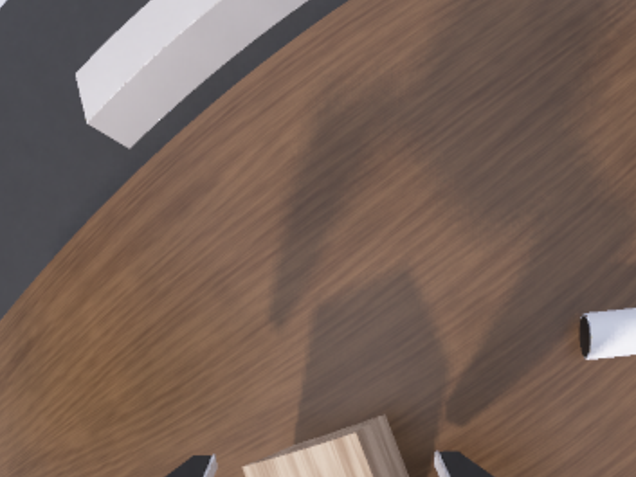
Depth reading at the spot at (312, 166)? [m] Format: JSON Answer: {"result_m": 0.167}
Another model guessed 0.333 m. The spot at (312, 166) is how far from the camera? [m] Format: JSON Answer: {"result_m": 0.167}
